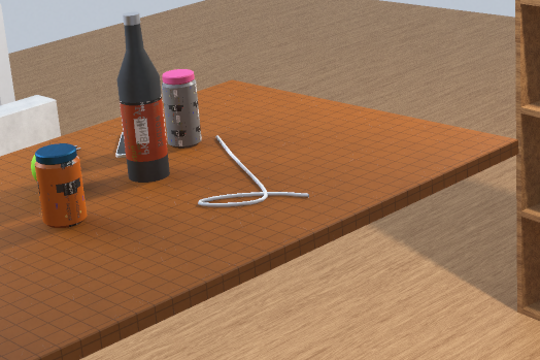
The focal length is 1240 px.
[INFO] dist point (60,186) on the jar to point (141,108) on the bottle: 0.24 m
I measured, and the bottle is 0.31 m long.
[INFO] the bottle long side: 0.31 m
